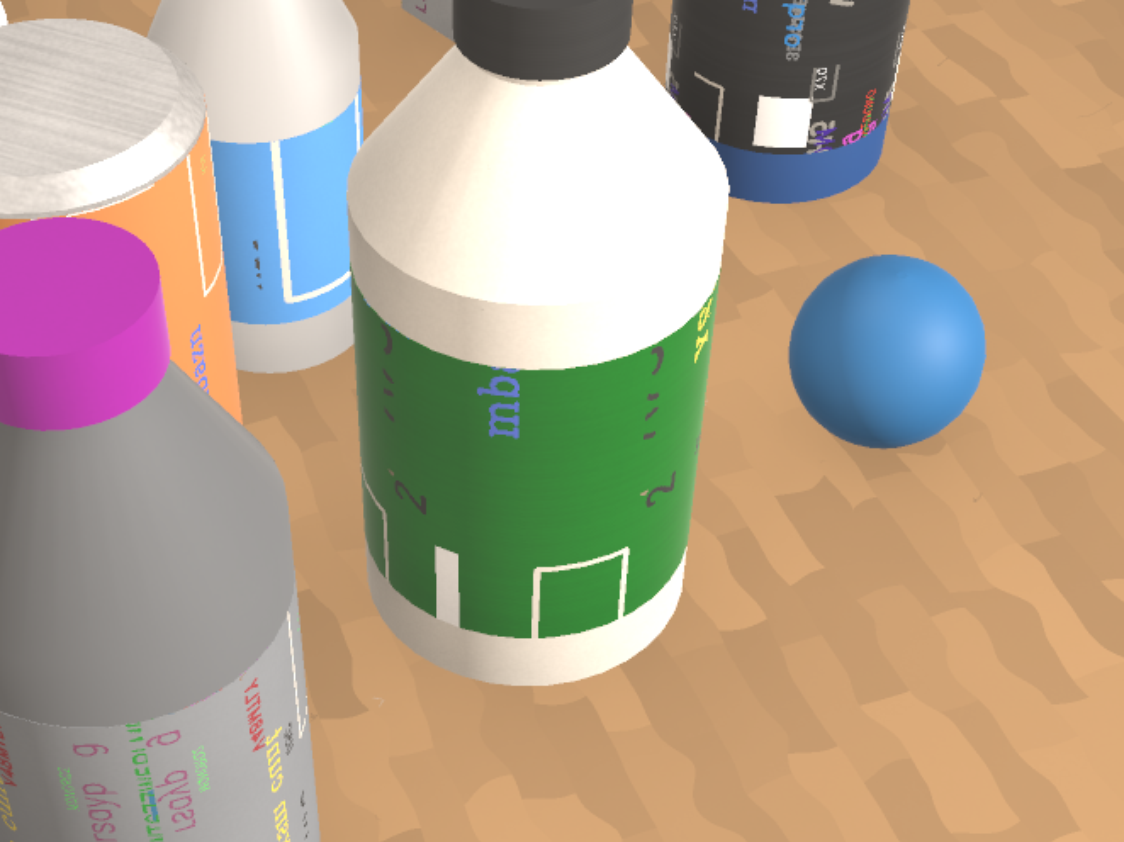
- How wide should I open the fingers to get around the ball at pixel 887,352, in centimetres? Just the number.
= 4.1
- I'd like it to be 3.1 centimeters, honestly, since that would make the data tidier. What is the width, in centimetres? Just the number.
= 4.1
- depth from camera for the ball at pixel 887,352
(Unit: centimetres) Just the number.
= 42.5
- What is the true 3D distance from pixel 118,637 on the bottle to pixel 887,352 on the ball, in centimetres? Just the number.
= 21.2
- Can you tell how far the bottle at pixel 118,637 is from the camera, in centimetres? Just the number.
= 28.4
